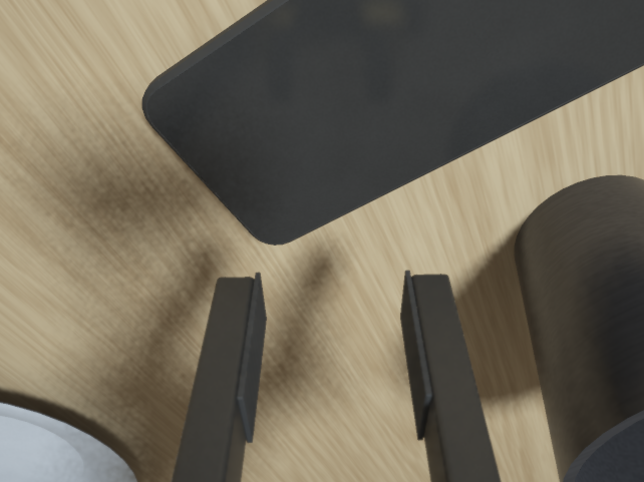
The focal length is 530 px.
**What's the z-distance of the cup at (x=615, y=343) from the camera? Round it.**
It's roughly 0.13 meters from the lens.

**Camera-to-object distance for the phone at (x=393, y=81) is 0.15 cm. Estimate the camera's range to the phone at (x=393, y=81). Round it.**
Roughly 0.15 meters. The 0.15 cm figure must have the wrong number or unit.

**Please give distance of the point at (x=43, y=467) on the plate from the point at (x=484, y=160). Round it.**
~0.3 meters

